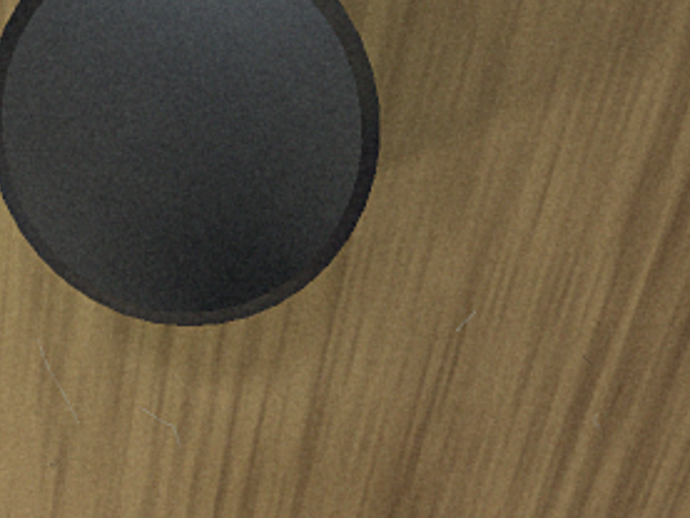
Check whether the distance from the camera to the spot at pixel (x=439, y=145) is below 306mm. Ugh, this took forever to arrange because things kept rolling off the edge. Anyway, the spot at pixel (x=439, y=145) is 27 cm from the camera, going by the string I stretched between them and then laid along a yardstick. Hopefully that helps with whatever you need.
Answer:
Yes
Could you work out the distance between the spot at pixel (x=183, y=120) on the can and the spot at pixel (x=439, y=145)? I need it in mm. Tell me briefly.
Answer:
Straight line: 131mm.
